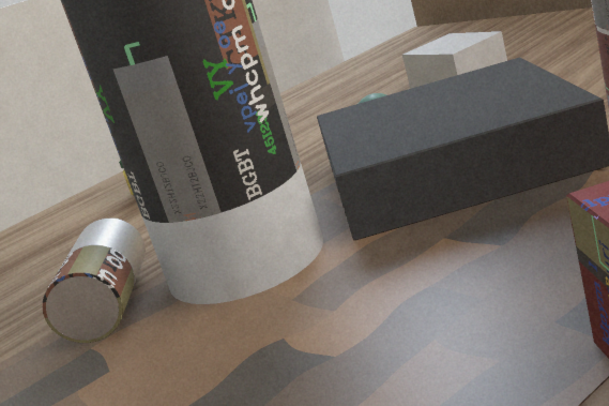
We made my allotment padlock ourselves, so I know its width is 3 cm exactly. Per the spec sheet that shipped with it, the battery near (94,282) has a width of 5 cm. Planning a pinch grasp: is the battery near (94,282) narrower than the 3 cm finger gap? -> No.
